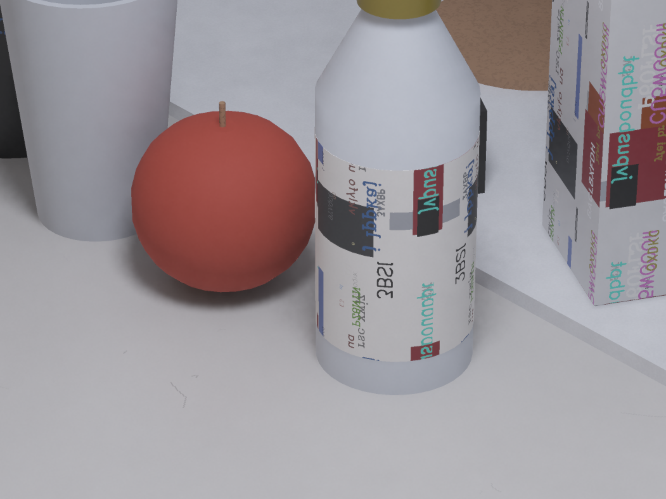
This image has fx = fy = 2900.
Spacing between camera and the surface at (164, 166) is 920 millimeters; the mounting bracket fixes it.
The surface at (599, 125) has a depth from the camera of 897 millimeters.
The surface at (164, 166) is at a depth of 920 millimeters.
